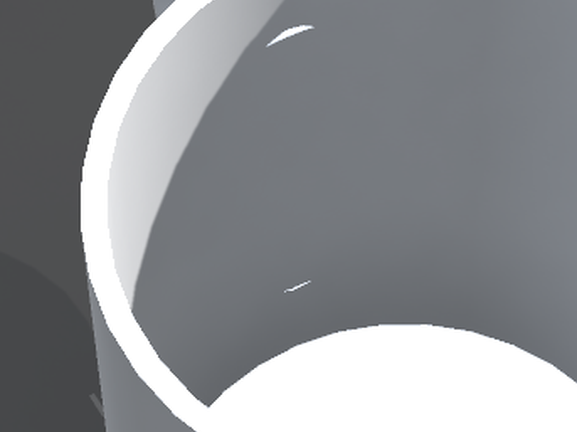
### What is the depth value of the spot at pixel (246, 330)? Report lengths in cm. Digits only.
55.4

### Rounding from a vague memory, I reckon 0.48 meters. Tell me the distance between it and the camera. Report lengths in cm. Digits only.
55.4

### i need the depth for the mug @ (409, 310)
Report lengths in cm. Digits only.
56.5

